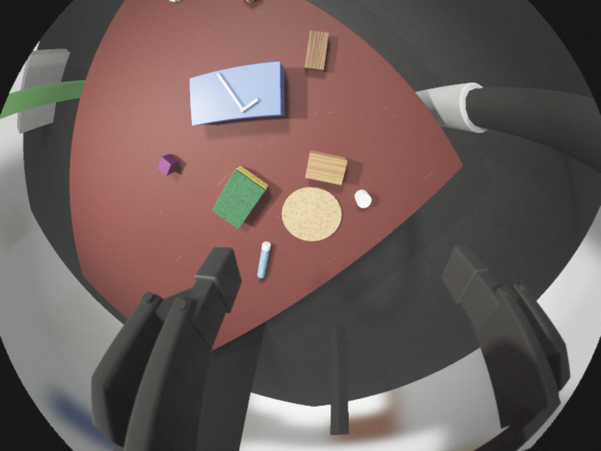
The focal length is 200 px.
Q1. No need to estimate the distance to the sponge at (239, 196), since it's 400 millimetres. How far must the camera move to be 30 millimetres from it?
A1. Going by the figure you gave, it's 370 millimetres.

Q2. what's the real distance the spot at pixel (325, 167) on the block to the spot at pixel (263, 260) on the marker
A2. Straight line: 284 millimetres.

